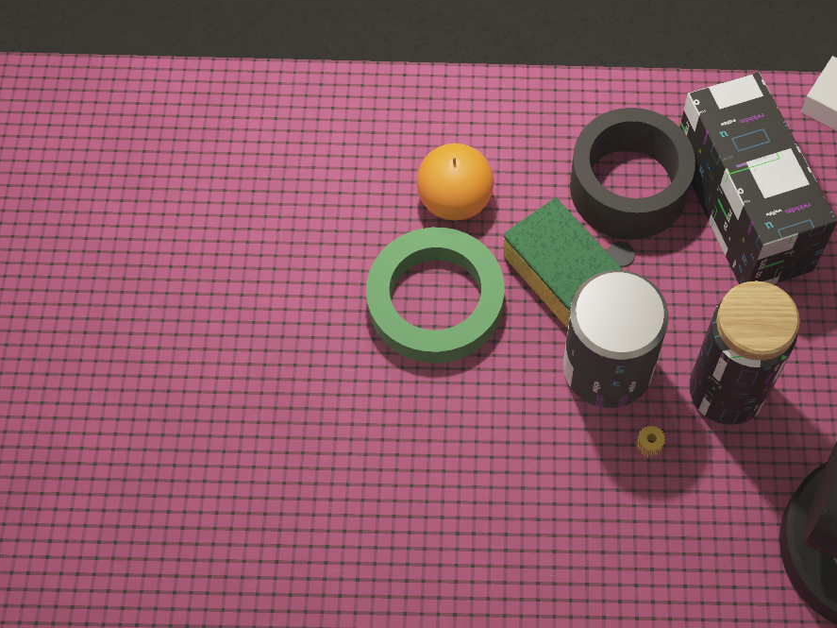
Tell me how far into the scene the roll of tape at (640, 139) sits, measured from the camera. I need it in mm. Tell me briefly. Roughly 1181 mm.
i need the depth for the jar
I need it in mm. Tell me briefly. About 964 mm.
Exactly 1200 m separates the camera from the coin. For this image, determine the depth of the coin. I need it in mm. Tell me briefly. About 1153 mm, going by the photo. Is 1200 m a typo?
